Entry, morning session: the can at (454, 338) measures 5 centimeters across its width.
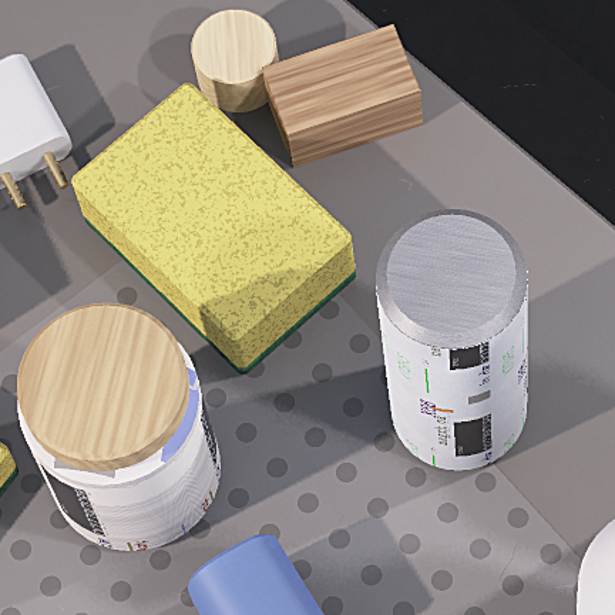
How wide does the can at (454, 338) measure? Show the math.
Actual span ≈ 5.0 cm (your figure)
So the width is 5.0 cm.
